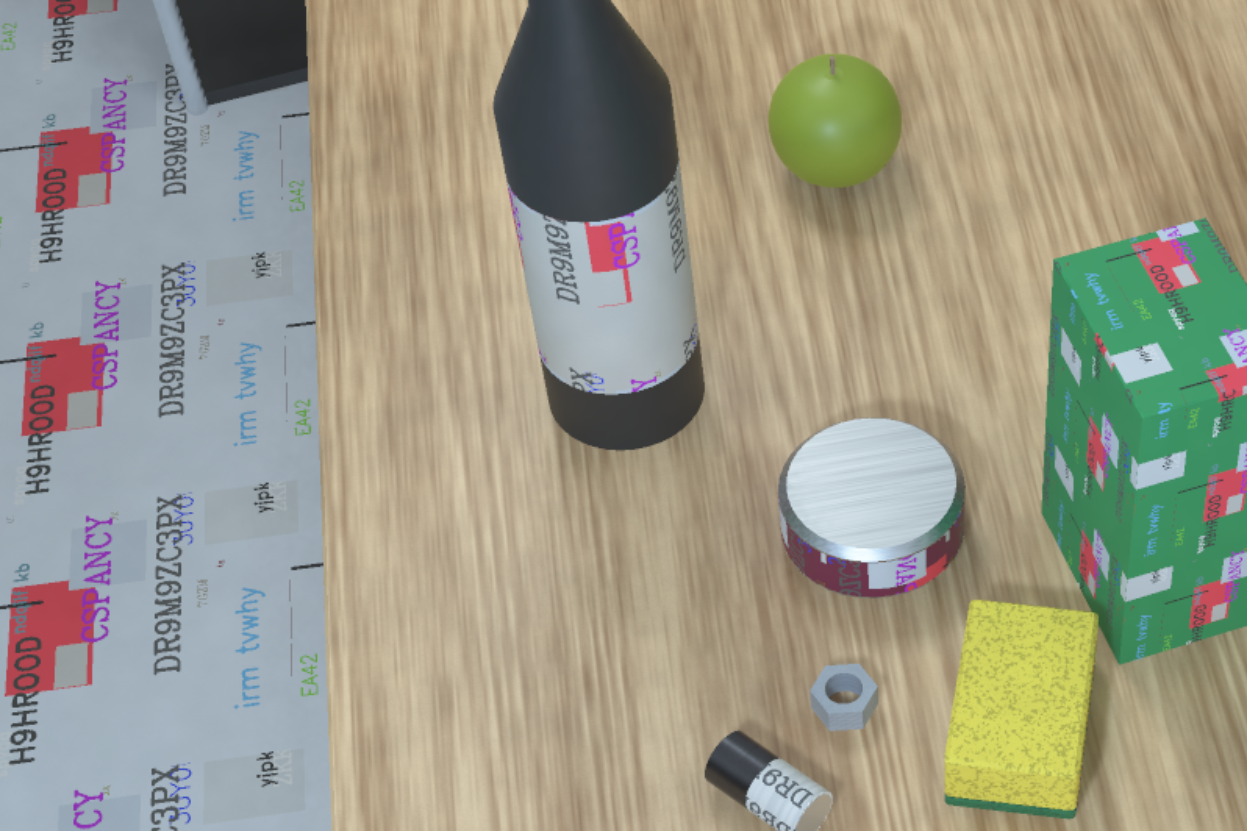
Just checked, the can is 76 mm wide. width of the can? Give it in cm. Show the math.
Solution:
Physical size = 7.6 cm, as given
So the width is 7.6 cm.
